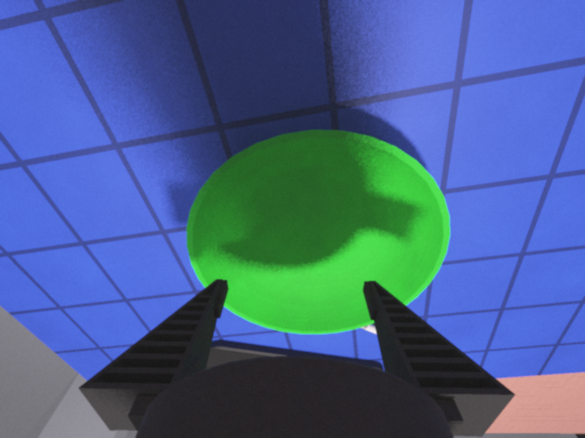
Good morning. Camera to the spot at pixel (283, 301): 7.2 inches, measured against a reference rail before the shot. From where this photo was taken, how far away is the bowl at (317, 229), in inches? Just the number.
6.4
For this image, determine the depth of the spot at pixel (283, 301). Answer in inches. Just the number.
7.2
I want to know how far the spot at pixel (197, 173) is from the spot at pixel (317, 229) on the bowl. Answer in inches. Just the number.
2.9
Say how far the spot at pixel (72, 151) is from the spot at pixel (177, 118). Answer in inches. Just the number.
2.4
